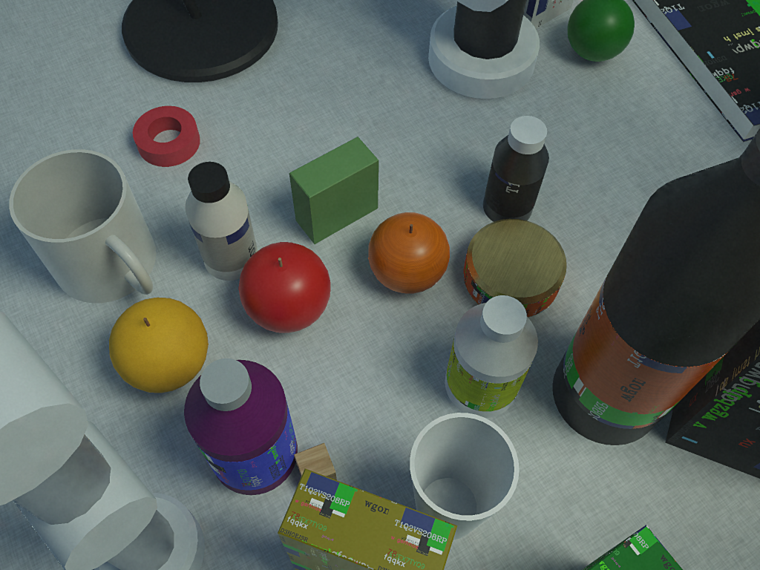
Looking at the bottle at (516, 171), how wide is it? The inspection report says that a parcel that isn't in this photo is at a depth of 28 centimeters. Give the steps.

Distance: about 64.8 cm
Endpoints: (491, 164), (543, 176)
Span in the image = sqrt((543 - 491)^2 + (176 - 164)^2) = 53 px
Focal length: about 760 px
Actual span = distance * span in the image / focal length = 64.8 * 53 / 760 = 4.5 cm
